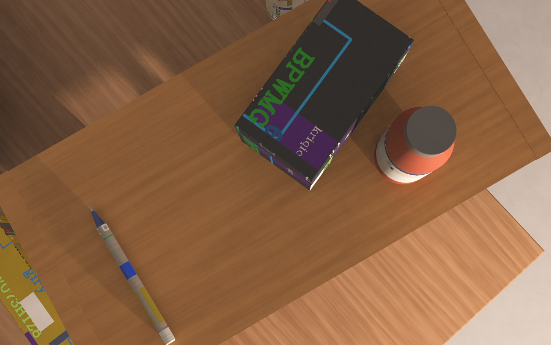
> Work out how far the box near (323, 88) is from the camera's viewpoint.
50.4cm
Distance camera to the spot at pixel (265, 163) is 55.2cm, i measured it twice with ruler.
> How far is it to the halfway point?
27.6cm
